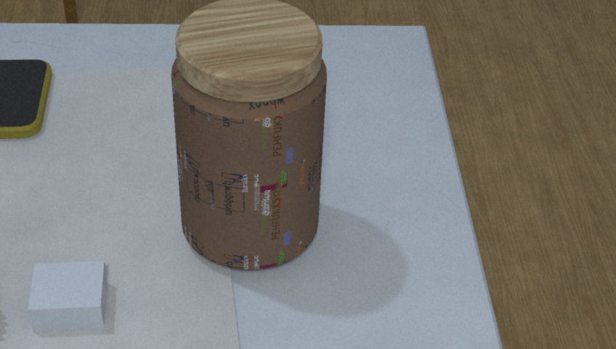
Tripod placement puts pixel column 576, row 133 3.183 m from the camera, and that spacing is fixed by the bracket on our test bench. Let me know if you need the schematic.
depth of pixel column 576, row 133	3.183 m
